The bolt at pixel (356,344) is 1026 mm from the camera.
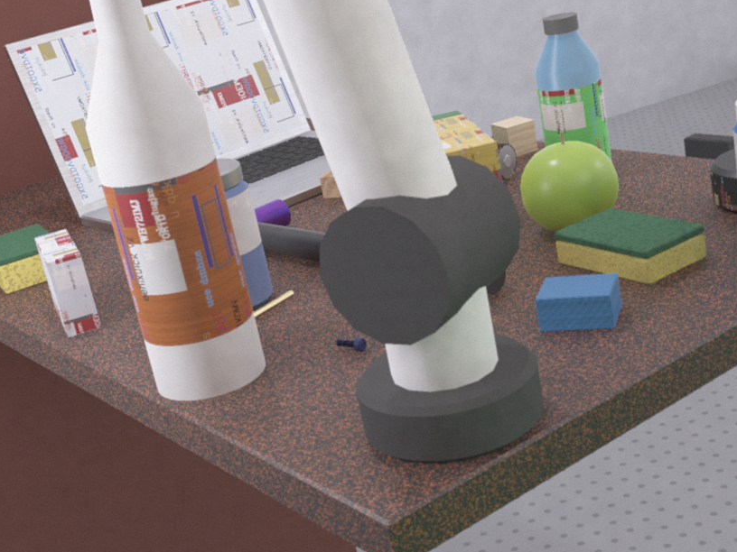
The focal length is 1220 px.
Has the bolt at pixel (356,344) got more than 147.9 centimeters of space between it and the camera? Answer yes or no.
No.
